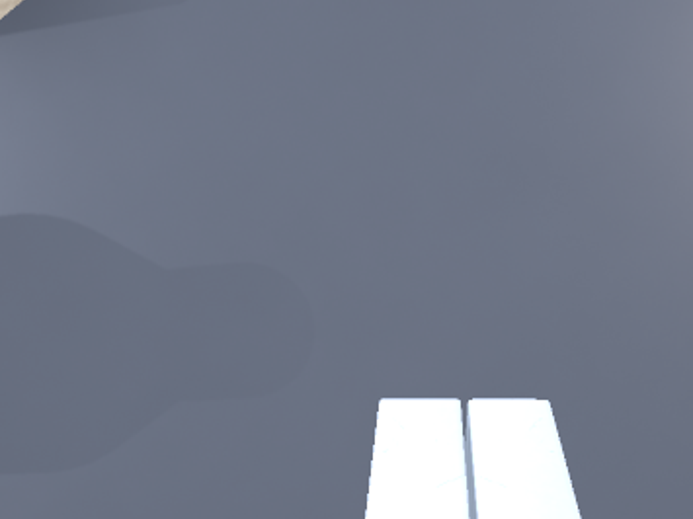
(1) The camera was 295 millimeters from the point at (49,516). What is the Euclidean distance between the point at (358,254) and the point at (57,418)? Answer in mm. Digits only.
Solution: 91
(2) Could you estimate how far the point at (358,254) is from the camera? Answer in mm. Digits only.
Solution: 279
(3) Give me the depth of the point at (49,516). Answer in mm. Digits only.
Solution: 295
